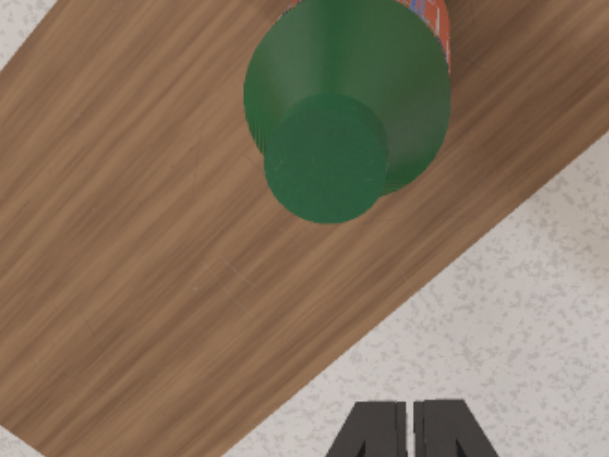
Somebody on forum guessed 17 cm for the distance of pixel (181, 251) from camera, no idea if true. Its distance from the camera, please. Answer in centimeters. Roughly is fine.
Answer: 42 cm
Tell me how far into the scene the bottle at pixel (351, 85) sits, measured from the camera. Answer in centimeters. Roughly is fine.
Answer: 22 cm
